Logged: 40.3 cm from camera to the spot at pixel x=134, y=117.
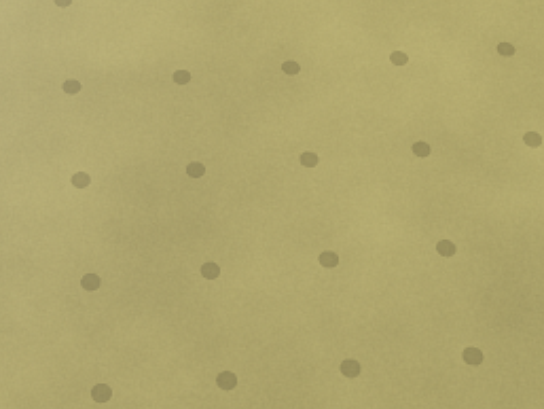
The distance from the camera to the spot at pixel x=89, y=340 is 36.4 cm.
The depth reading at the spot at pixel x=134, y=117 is 40.3 cm.
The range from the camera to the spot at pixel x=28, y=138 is 39.6 cm.
